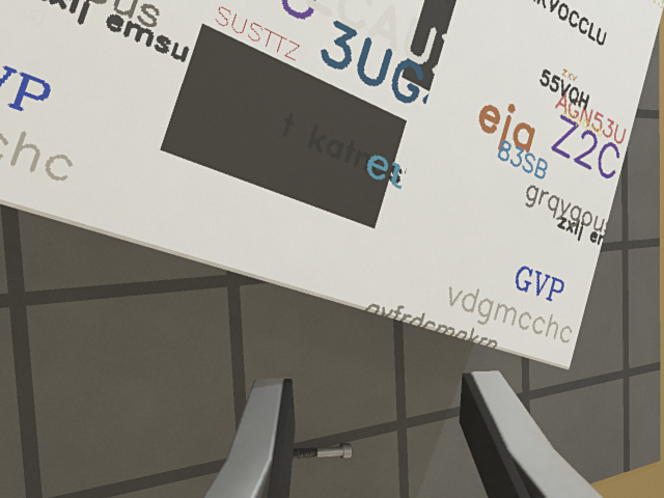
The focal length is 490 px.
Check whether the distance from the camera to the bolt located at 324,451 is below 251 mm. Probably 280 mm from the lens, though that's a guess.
Yes.
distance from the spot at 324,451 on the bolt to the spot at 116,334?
Straight-line distance, the spot at 324,451 on the bolt to the spot at 116,334: 73 mm.
